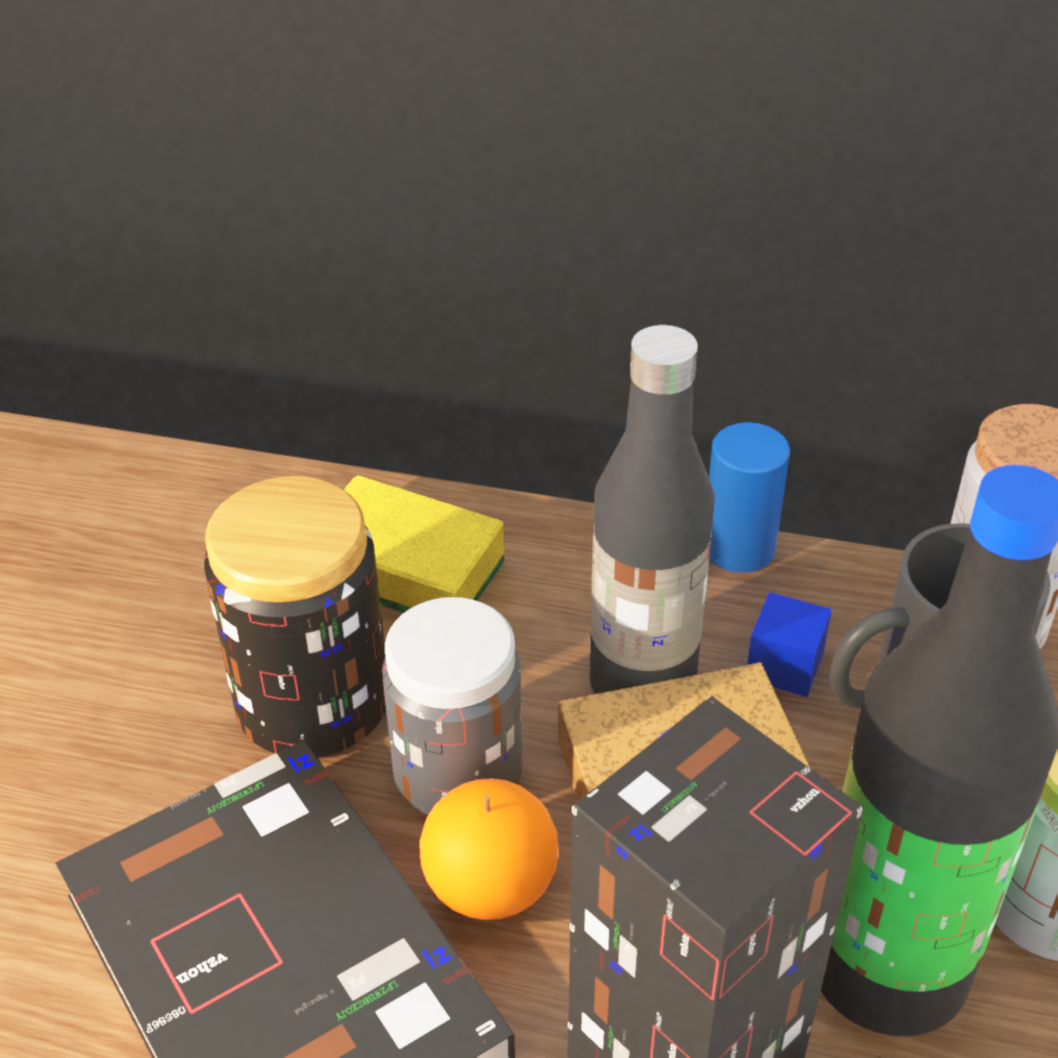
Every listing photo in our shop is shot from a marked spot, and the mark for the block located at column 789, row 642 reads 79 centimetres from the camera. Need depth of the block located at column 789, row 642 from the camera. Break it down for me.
Depth: about 79.0 cm (from the question)
So the depth is 79.0 cm.
